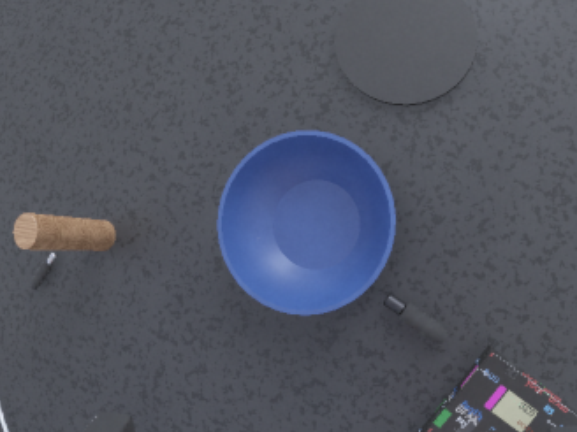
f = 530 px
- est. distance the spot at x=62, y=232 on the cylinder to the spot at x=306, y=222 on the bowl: 0.169 m
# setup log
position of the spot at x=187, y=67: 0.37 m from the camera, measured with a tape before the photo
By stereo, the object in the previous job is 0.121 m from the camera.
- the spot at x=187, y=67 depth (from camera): 0.37 m
